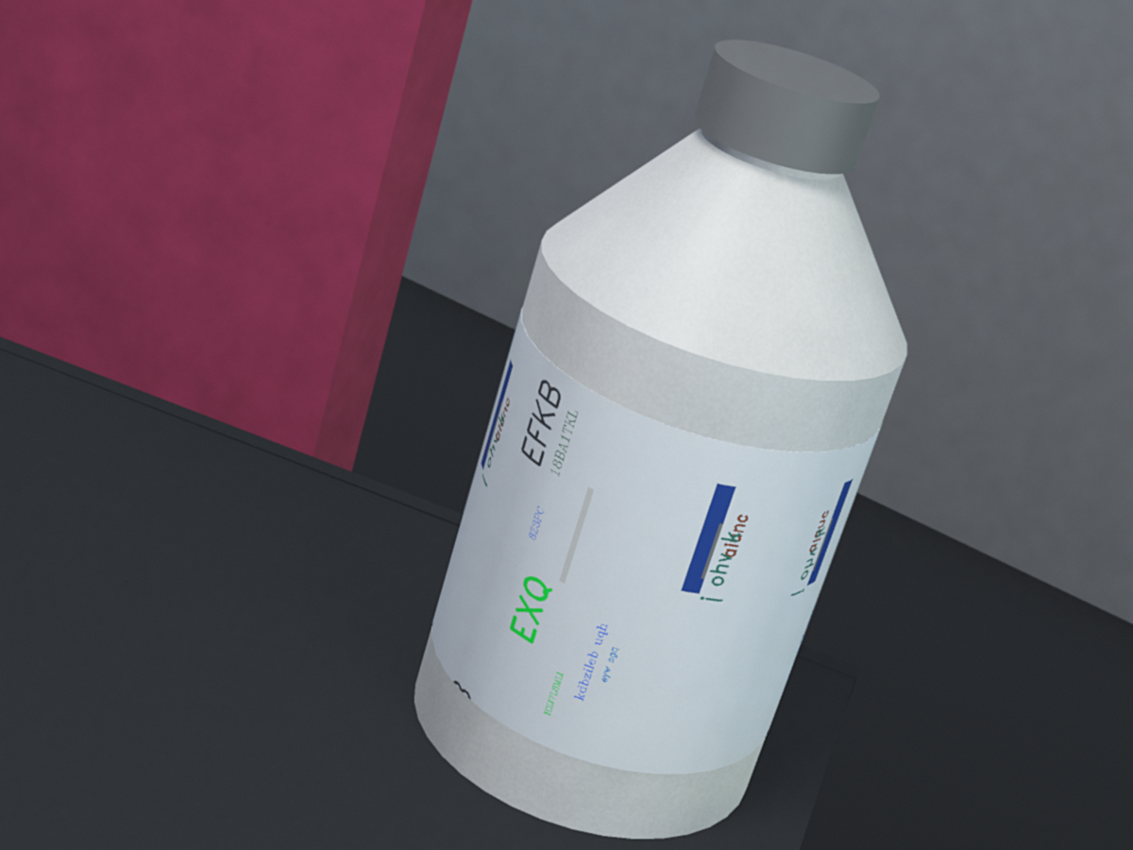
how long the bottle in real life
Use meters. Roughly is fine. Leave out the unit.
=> 0.15
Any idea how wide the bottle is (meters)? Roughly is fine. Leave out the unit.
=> 0.07
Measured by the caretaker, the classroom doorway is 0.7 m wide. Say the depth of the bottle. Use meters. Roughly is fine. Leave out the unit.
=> 0.36
